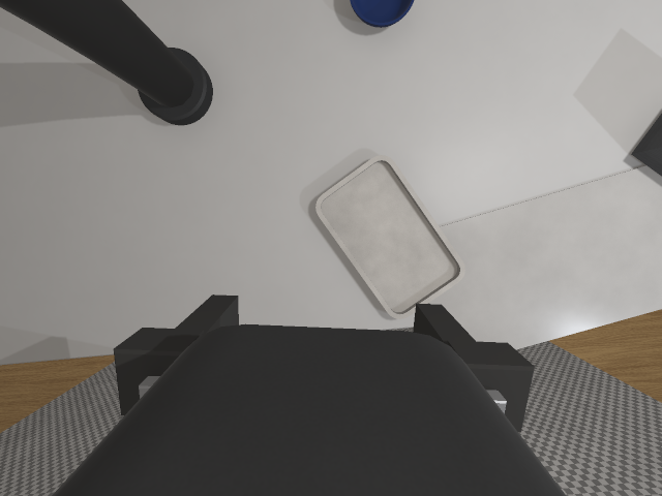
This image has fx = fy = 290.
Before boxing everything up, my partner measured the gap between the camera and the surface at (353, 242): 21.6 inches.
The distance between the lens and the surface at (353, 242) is 21.6 inches.
